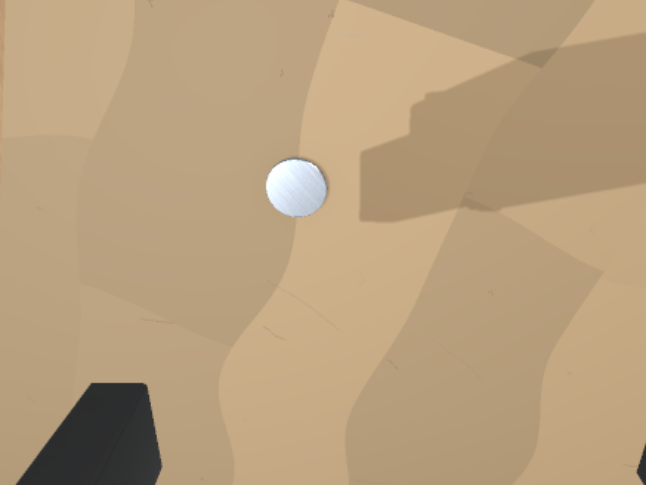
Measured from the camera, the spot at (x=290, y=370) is 7.8 inches away.
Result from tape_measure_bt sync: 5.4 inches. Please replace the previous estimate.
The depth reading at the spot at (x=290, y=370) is 5.4 inches.
